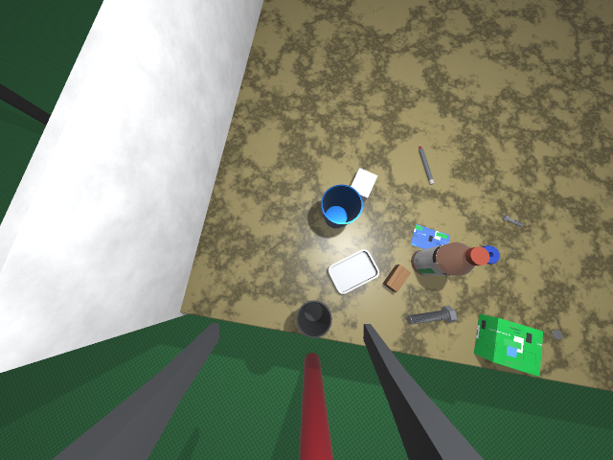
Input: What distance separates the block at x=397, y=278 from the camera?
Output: ~498 mm
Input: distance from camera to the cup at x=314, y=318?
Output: ~504 mm
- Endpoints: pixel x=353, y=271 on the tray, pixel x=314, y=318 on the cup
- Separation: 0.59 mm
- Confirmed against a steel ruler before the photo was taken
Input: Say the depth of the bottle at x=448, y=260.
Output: ~398 mm
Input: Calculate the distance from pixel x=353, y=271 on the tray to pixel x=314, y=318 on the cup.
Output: That 0.59 mm doesn't fit this picture. I'd estimate 141 mm.
